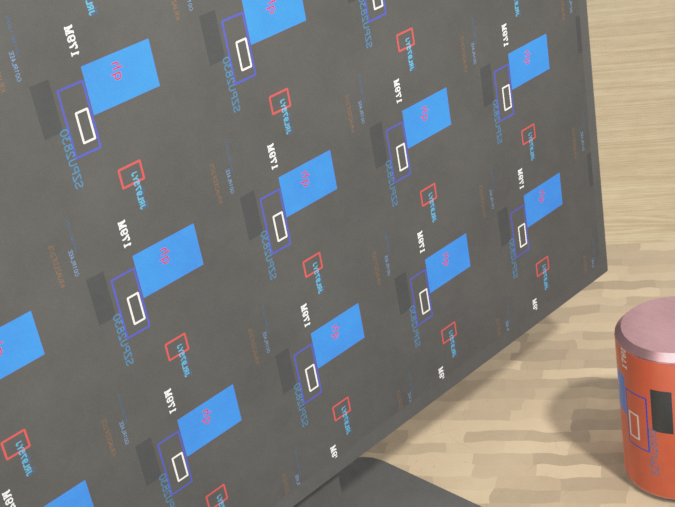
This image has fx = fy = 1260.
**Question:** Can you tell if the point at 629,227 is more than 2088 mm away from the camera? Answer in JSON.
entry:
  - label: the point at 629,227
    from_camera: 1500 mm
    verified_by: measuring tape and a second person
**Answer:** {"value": false}

